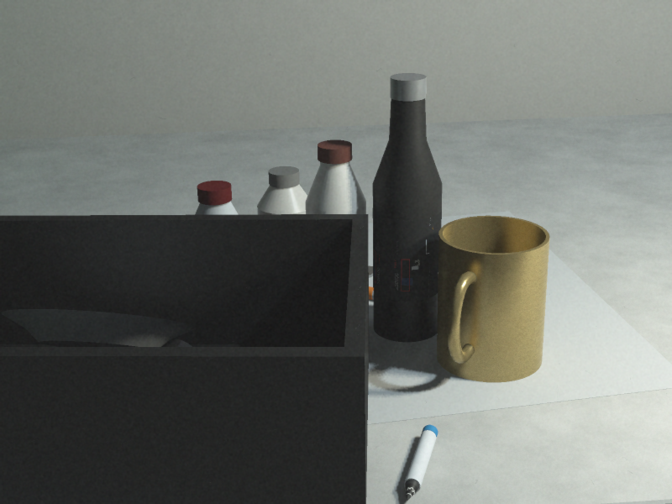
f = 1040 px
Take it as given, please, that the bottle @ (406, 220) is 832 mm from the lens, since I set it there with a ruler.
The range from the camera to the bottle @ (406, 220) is 832 mm.
